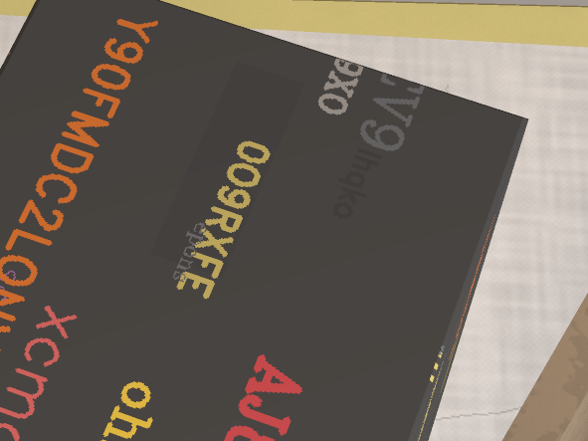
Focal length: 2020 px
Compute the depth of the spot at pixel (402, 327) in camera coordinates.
26 centimetres

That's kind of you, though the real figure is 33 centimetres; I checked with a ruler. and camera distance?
33 centimetres

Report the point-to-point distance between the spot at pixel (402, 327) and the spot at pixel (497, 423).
29 centimetres

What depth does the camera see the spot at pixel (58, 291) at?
33 centimetres

